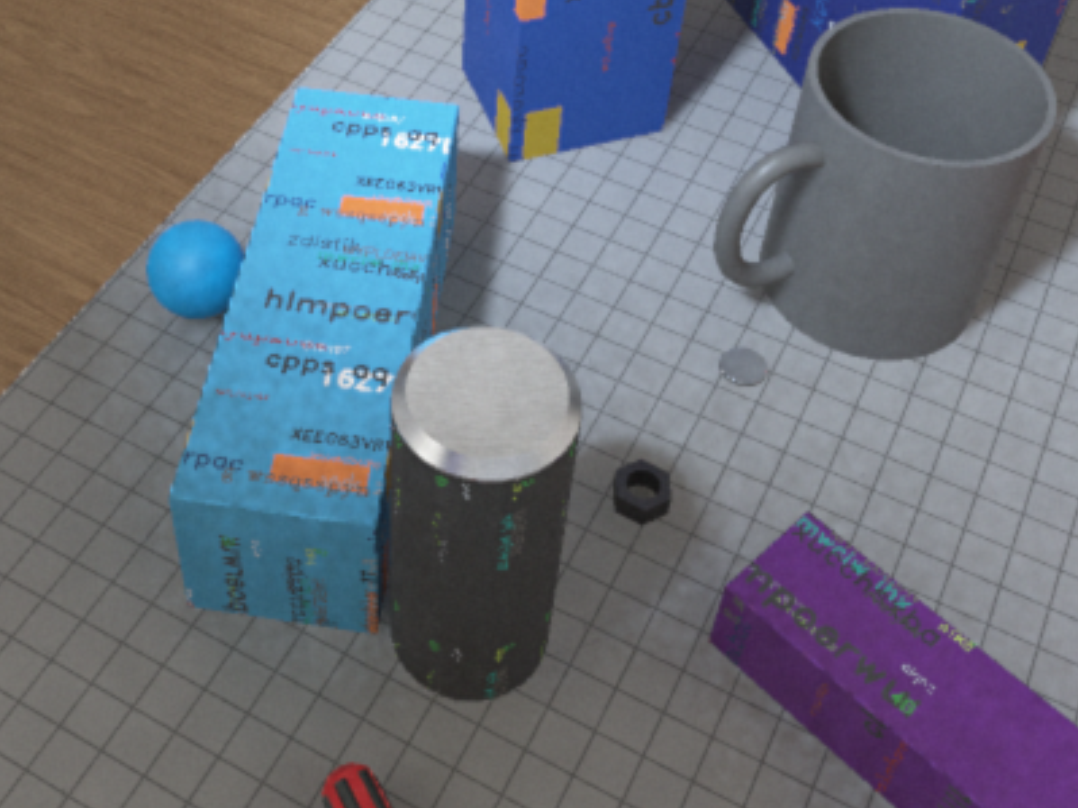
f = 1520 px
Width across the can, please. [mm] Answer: I'd put it at 50 mm.
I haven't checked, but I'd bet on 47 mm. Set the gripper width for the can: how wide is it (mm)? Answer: My estimate is 50 mm.
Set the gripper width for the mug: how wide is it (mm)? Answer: About 85 mm across.
